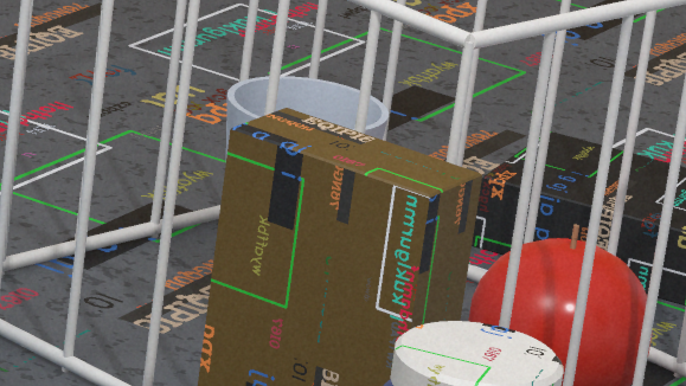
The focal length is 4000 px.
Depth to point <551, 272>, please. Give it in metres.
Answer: Roughly 1.67 meters from the viewpoint.
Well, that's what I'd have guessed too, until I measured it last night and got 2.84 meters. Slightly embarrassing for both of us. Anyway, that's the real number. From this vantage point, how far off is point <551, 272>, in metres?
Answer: 2.84 meters.
